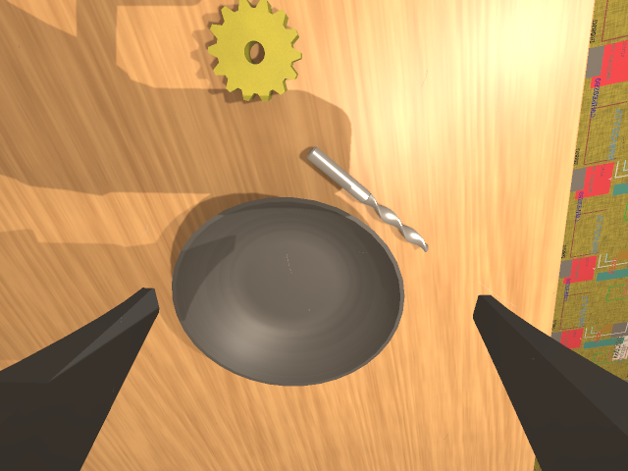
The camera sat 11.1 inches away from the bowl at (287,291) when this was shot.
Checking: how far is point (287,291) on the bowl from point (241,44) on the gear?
~7.2 inches
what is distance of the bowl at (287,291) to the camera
11.1 inches
